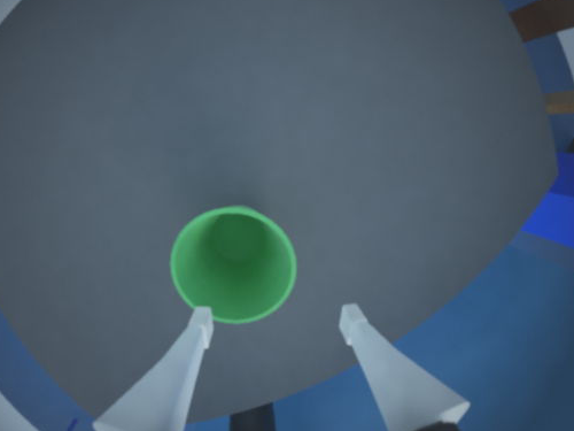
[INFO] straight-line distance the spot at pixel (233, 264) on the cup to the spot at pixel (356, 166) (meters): 0.154
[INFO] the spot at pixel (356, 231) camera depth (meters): 0.254
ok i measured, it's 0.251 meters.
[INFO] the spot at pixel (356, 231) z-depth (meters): 0.251
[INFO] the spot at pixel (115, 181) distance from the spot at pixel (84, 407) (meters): 0.457
